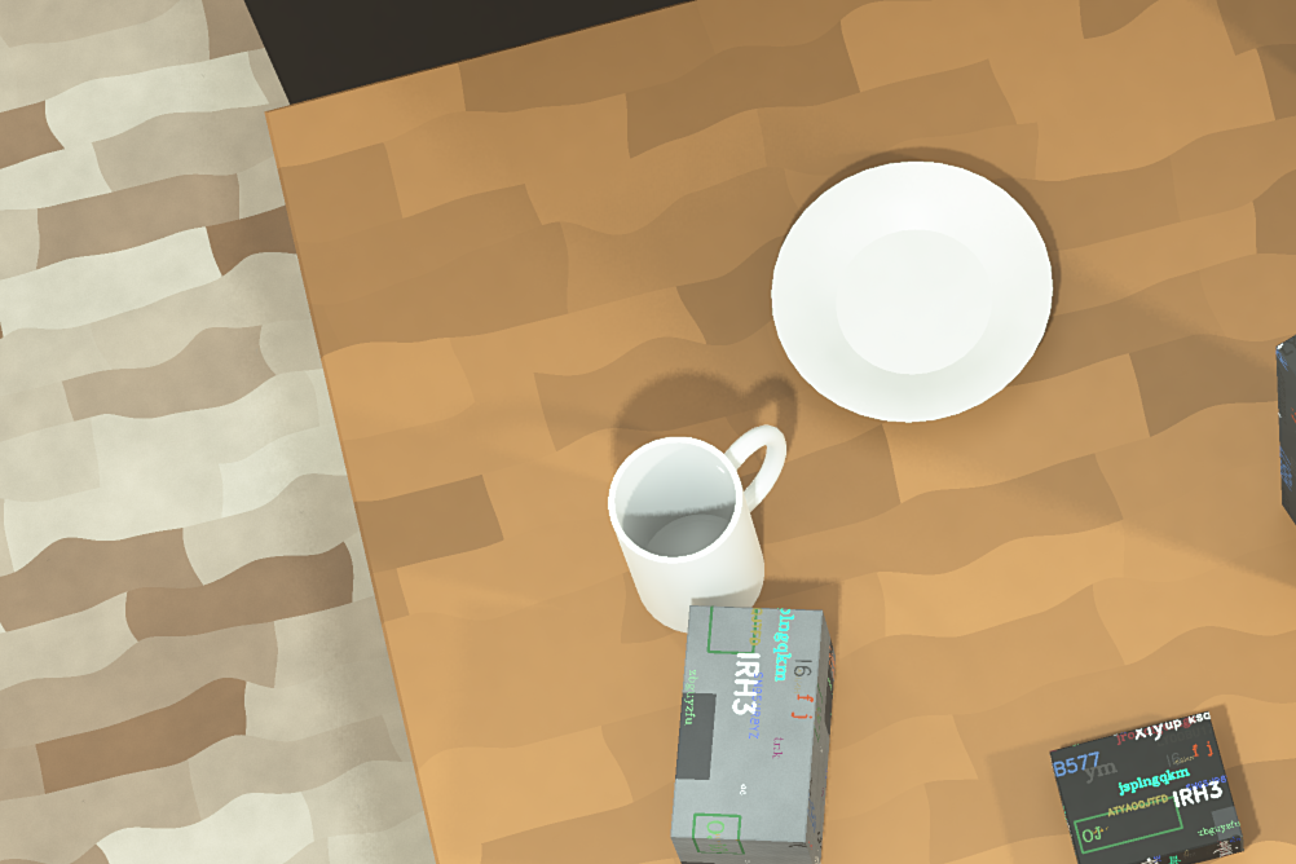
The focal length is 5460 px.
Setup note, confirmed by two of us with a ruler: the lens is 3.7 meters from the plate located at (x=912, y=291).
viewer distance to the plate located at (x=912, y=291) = 3.7 meters
